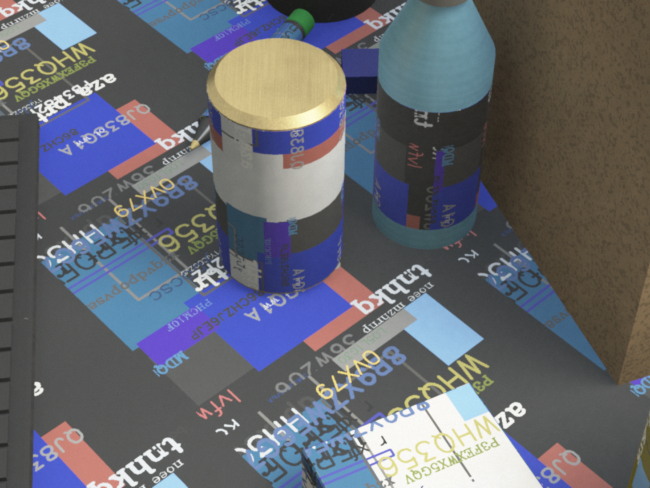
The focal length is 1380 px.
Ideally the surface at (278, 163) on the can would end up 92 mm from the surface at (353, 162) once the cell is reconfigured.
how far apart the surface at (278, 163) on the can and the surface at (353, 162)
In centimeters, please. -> 14.7
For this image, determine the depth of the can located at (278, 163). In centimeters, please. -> 64.9
